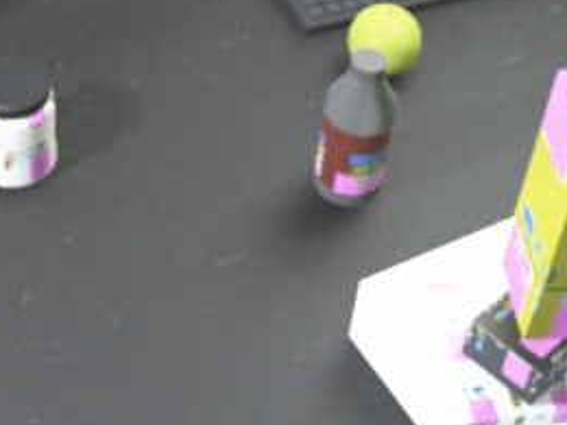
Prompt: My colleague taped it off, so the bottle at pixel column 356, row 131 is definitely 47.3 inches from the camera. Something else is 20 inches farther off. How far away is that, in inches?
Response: 67.3 inches

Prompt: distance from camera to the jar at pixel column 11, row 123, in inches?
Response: 46.8 inches

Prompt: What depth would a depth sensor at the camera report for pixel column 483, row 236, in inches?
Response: 45.8 inches

